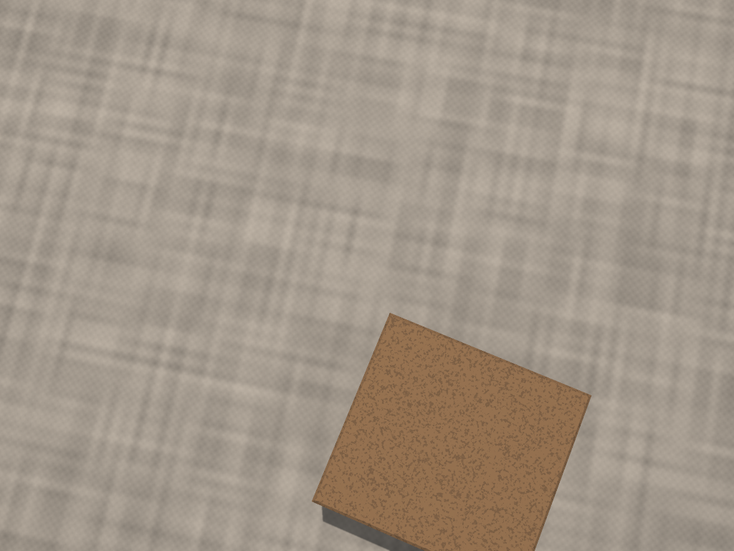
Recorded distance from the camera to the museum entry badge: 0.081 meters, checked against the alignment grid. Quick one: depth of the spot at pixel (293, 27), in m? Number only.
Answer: 0.289
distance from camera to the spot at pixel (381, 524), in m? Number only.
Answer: 0.227
